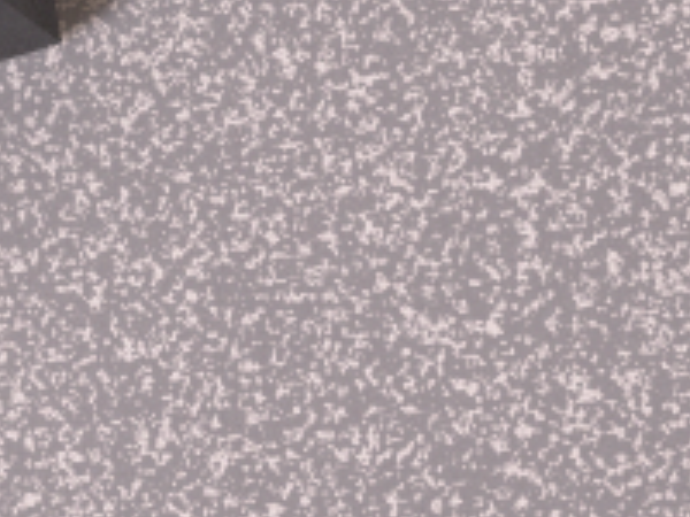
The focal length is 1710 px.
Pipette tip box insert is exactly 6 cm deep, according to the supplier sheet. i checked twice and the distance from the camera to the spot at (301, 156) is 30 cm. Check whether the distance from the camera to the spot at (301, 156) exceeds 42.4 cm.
No
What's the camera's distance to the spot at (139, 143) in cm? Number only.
30.9
